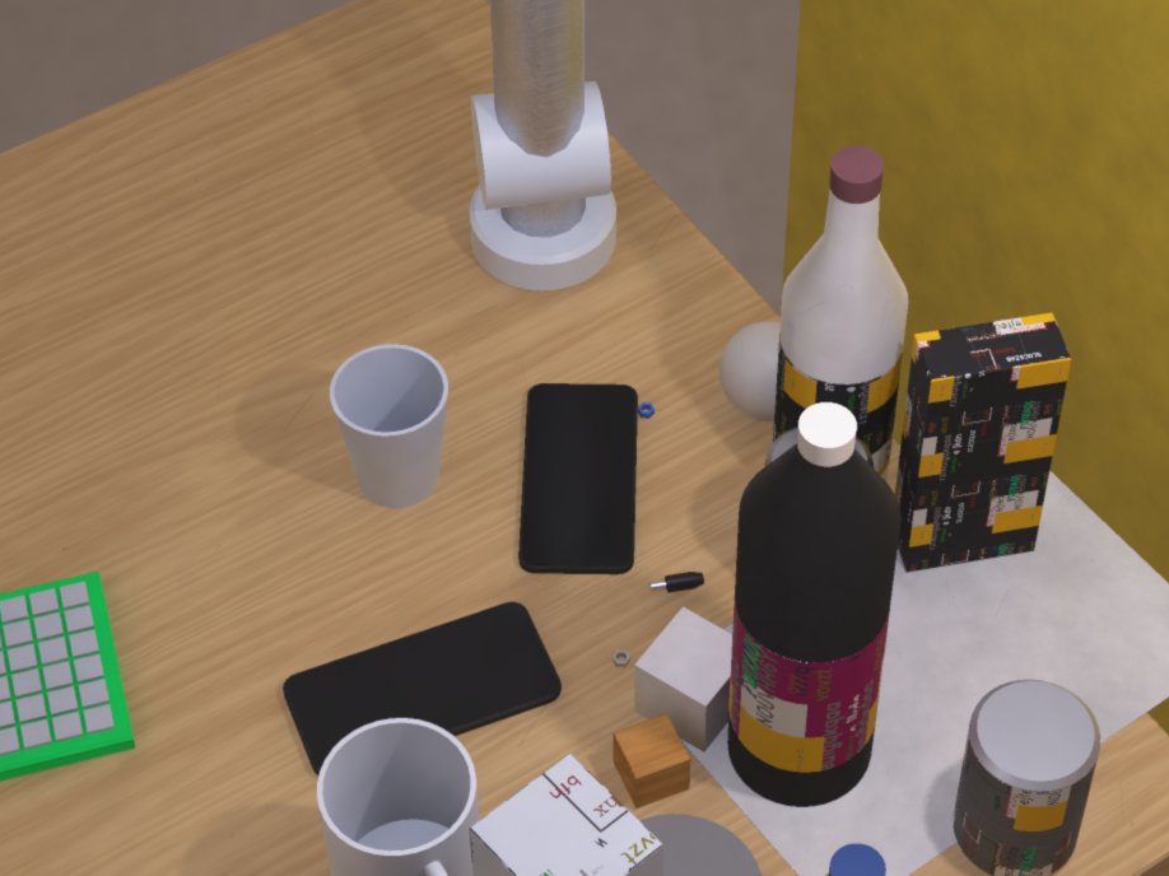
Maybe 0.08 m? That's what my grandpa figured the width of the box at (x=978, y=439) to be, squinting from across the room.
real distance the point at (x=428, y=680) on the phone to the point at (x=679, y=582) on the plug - 0.17 m
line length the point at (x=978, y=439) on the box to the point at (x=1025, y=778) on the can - 0.23 m
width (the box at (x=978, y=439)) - 0.09 m
